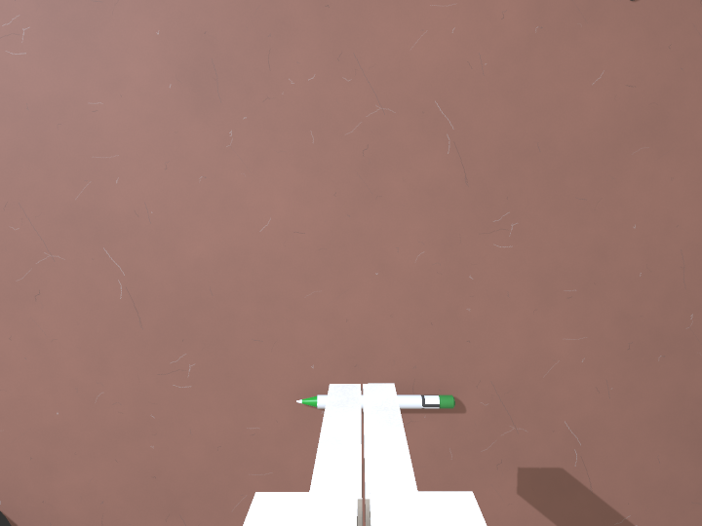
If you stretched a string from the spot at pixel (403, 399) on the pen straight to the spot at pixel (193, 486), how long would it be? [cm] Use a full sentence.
Measured point to point, the spot at pixel (403, 399) on the pen and the spot at pixel (193, 486) are 15.1 cm apart.

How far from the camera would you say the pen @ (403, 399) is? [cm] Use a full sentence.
Along the camera's viewing axis, the pen @ (403, 399) is 25.3 cm out.

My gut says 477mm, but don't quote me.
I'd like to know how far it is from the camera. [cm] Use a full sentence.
The pen @ (403, 399) is at a depth of 25.3 cm.

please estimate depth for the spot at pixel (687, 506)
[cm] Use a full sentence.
In camera coordinates, the spot at pixel (687, 506) has a depth of 27.1 cm.

